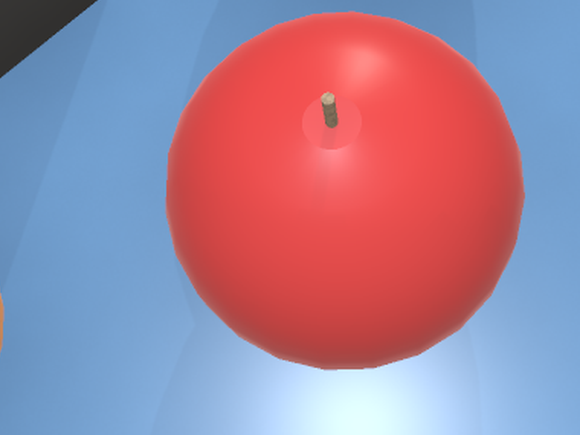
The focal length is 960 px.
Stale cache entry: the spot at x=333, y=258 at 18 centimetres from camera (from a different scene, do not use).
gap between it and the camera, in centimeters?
Roughly 18.2 cm.

